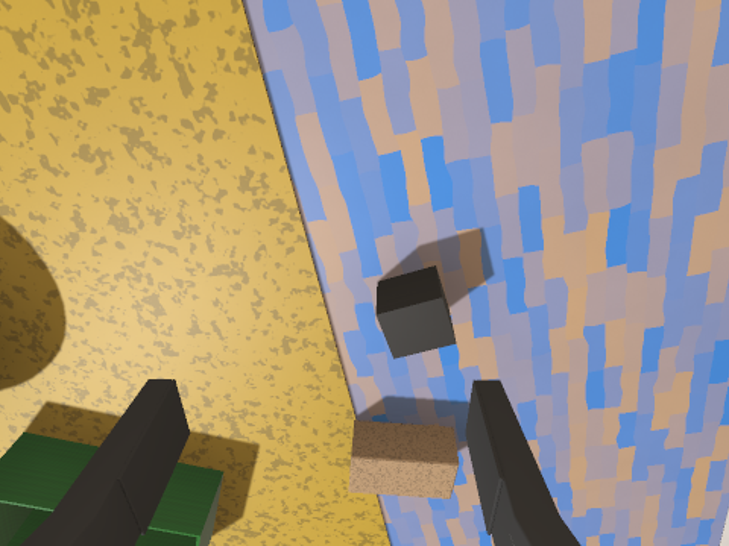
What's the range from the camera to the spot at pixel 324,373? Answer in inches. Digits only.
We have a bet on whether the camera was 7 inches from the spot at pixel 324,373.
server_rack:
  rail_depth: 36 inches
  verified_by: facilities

11

